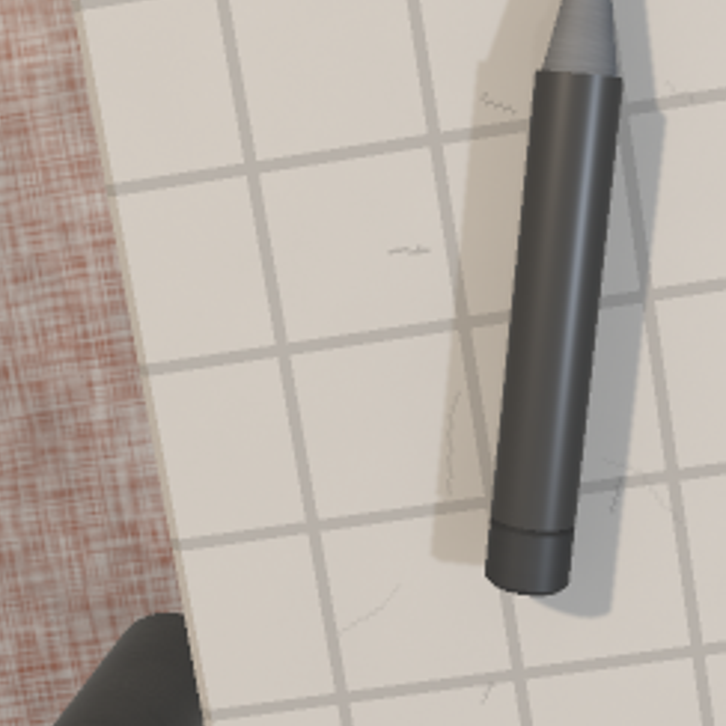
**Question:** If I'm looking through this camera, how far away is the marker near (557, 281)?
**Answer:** 8.3 inches.

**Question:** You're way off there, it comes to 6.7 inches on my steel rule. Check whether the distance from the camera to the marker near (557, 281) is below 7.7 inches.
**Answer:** yep

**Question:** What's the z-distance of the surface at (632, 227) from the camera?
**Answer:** The depth is 7 inches.

